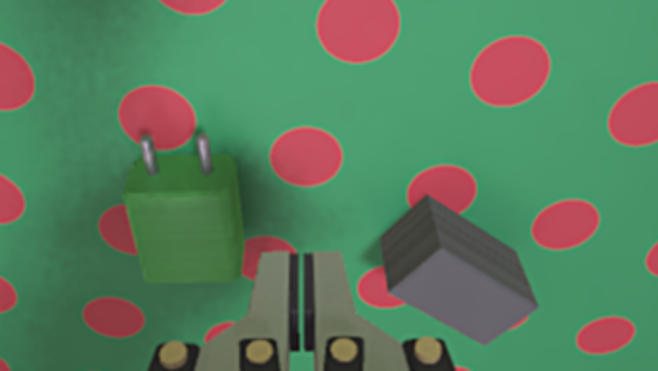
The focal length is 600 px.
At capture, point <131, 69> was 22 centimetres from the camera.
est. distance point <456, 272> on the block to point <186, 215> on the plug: 10.7 centimetres
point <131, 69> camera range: 22 centimetres
